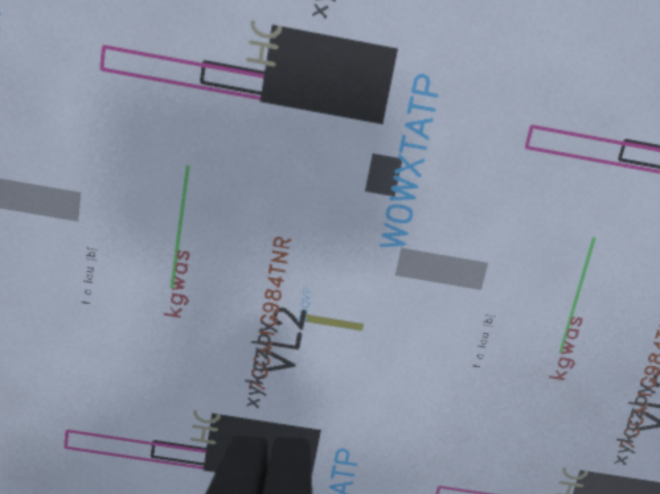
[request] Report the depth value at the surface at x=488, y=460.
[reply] 0.191 m
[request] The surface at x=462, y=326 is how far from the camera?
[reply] 0.18 m
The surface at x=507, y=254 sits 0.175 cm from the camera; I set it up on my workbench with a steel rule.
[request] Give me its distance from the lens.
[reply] Roughly 0.175 m. The 0.175 cm figure must have the wrong number or unit.
